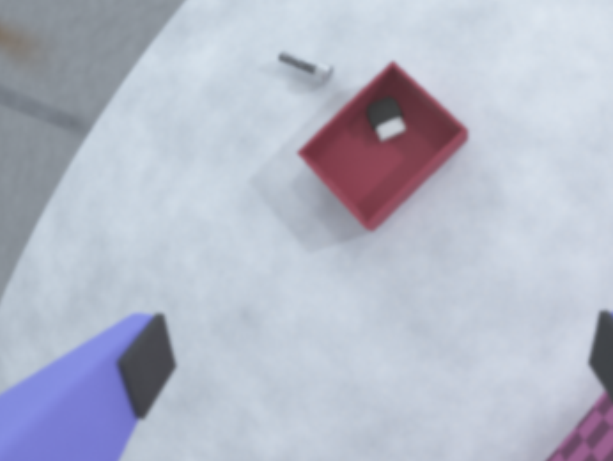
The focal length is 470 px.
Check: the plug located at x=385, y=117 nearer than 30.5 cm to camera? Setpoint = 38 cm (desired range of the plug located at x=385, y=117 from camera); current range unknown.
No
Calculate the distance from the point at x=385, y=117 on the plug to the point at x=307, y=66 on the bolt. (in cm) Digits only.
8.7
